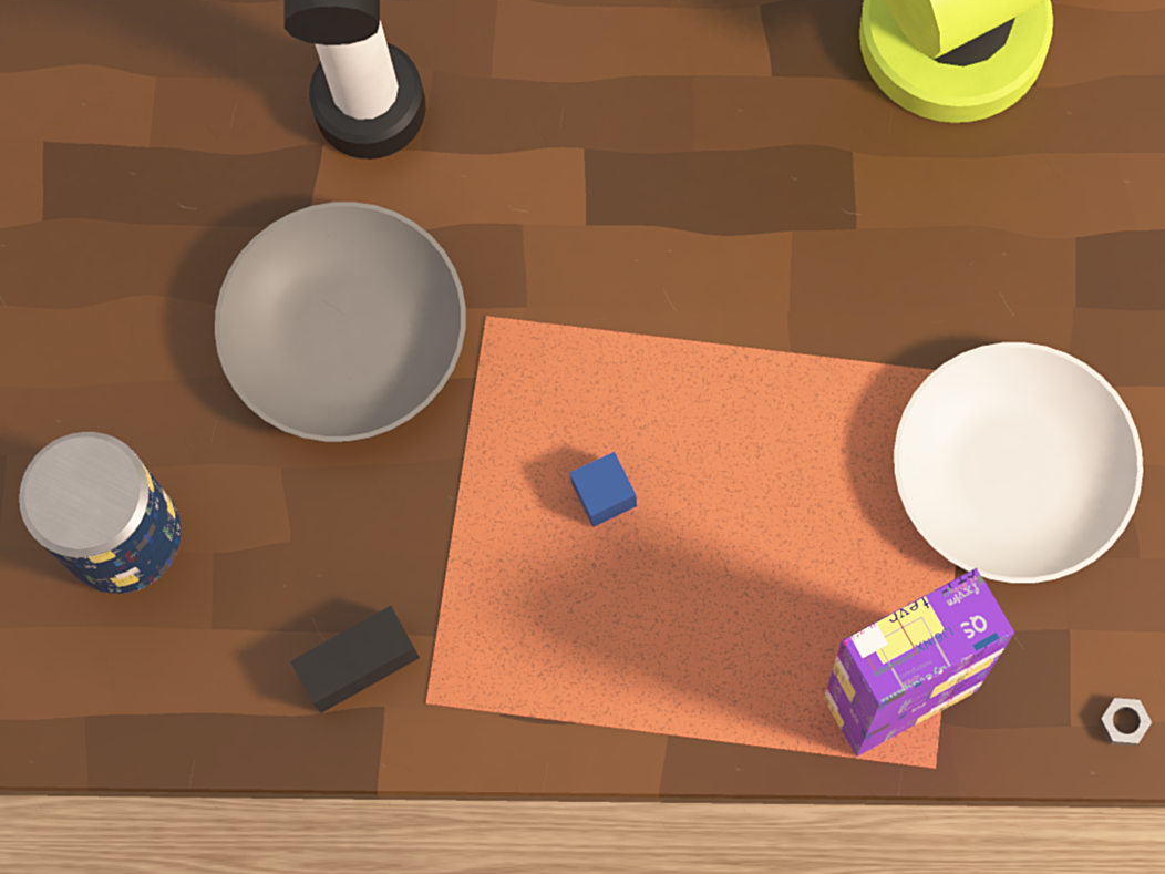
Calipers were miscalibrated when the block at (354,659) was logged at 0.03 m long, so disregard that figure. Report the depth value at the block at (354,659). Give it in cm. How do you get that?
True size ≈ 6.7 cm
Opposite edges: (305, 687), (404, 632)
Size in the image = √((404 − 305)² + (687 − 632)²) = 113 px
Focal length ≈ 2600 px
Depth = focal length × true size ÷ size in the image = 2600 × 6.7 ÷ 113 = 154.2 cm
